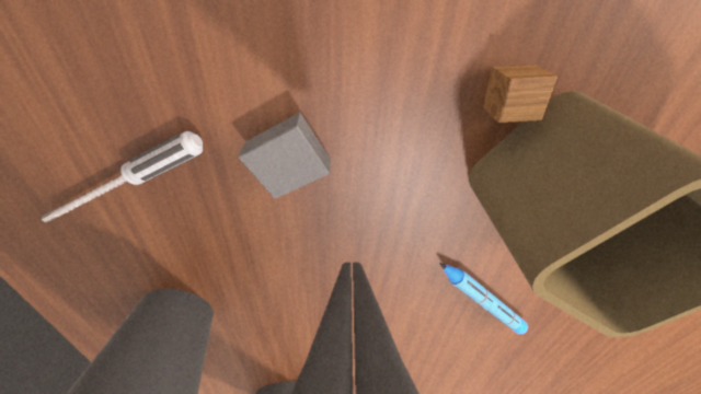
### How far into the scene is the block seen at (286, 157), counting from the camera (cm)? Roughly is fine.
Approximately 15 cm.

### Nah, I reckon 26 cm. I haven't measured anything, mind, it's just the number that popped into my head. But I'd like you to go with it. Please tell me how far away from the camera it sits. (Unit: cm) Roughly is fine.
The depth is 15 cm.

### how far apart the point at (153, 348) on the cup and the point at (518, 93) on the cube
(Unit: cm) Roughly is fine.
~27 cm

